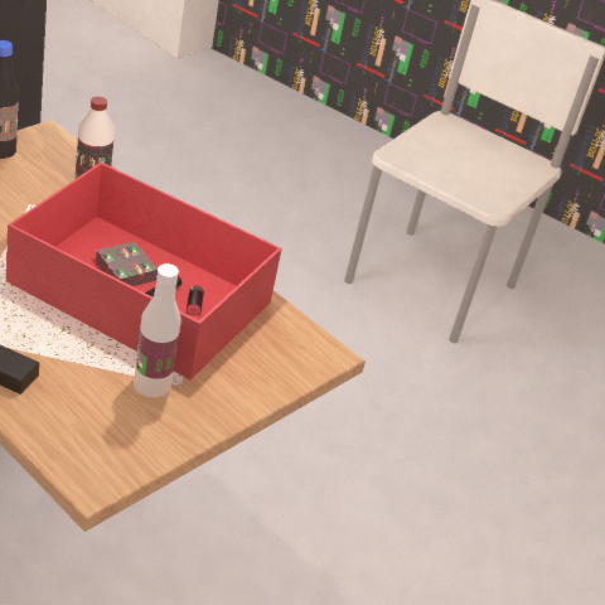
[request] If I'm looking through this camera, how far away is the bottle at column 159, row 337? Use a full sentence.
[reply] The bottle at column 159, row 337 sits 1.84 m from the camera.
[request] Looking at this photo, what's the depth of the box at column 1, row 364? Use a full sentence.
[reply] Seen from the camera, the box at column 1, row 364 lies at a depth of 1.88 m.
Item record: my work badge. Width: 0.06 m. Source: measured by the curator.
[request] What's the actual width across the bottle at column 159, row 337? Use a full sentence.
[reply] The physical width of the bottle at column 159, row 337 comes out to 0.06 m.
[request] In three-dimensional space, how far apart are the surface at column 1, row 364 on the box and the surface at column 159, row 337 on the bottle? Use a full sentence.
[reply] A string stretched from the surface at column 1, row 364 on the box to the surface at column 159, row 337 on the bottle would measure 0.25 m.
